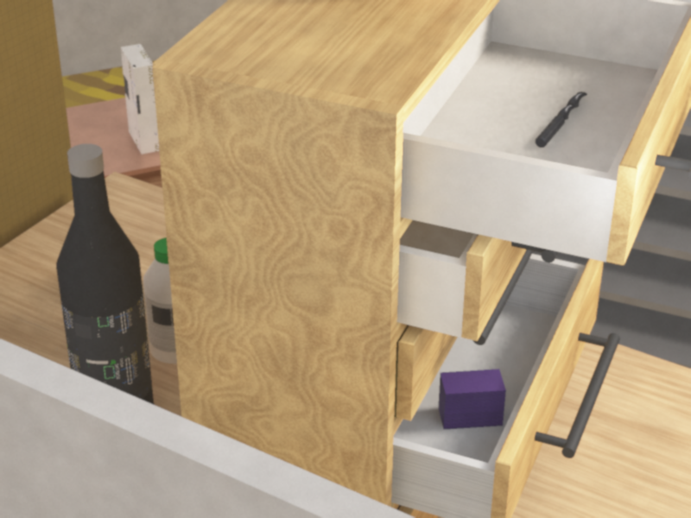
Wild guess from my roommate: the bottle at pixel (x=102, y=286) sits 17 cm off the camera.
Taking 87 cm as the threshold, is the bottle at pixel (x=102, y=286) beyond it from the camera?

yes

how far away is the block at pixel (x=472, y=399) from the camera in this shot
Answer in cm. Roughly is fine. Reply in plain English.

The camera is 115 cm from the block at pixel (x=472, y=399).

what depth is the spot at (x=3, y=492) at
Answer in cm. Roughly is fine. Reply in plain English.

It's roughly 68 cm from the lens.

